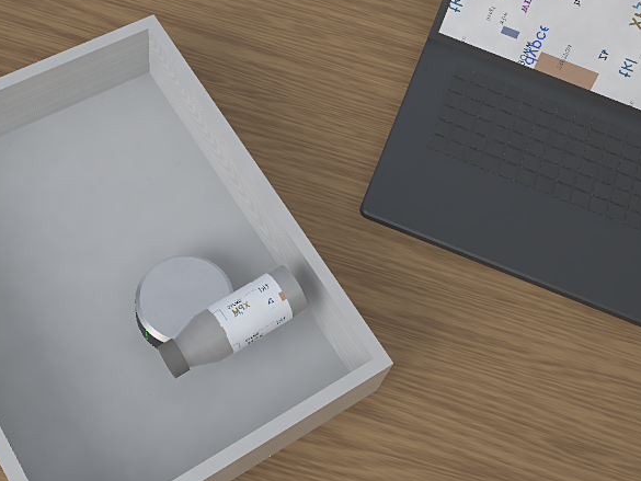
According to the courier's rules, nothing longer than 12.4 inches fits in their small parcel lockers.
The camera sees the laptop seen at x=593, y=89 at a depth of 40.6 inches.
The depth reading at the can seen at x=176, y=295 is 33.5 inches.
